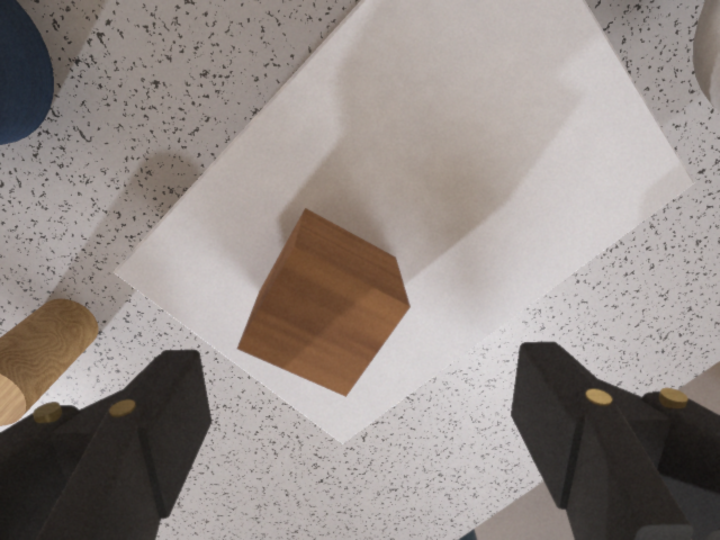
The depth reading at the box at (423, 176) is 12 centimeters.
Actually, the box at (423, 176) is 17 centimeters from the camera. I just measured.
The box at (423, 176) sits 17 centimeters from the camera.
